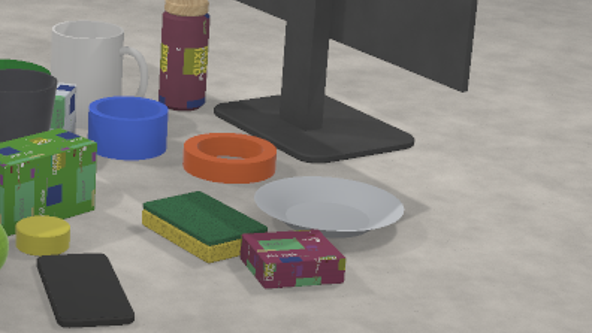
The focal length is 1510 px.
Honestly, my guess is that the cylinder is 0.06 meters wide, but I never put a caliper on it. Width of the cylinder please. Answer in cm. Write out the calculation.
Distance ≈ 146.1 cm
Edges: (15, 235), (69, 235)
Size in pixels = 69 − 15 = 54 px
Real size = distance × size in pixels ÷ focal length = 146.1 × 54 ÷ 1510 = 5.2 cm
